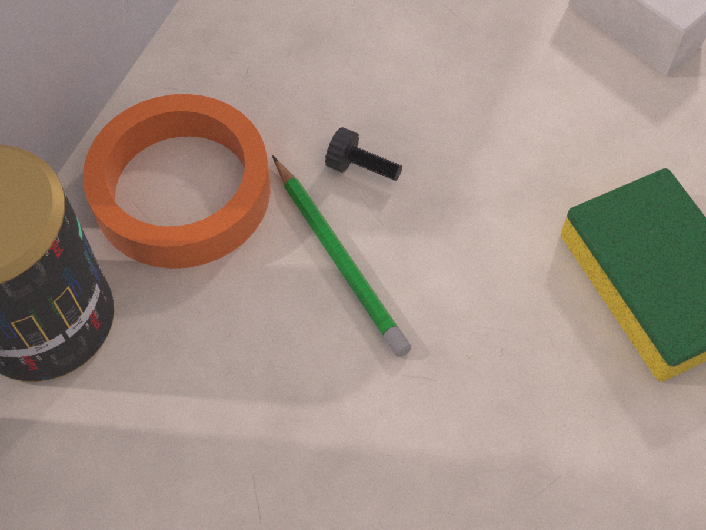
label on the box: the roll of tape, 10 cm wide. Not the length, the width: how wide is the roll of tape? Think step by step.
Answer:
Physical size = 10.0 cm (your figure)
No estimate is needed, so the answer is 10.0 cm.
